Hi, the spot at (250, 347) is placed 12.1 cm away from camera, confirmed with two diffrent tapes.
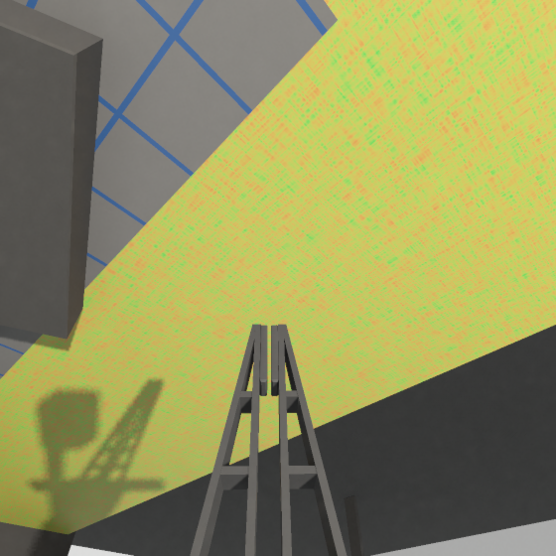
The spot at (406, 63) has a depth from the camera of 18.3 cm.
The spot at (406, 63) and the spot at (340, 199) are 8.1 cm apart.
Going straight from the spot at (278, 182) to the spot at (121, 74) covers 10 cm.
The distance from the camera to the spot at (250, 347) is 12.1 cm.
